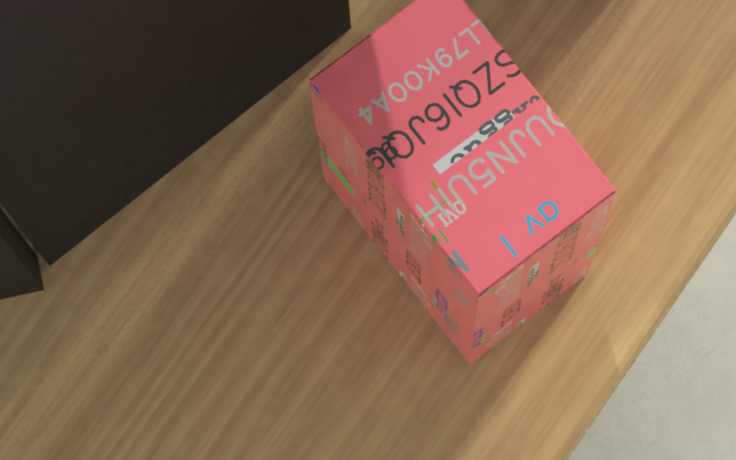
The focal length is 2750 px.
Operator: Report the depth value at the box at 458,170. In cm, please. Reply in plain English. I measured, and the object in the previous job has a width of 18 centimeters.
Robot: It's about 95 centimeters away.
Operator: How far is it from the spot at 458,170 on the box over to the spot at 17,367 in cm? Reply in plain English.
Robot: 24.7 centimeters or so.
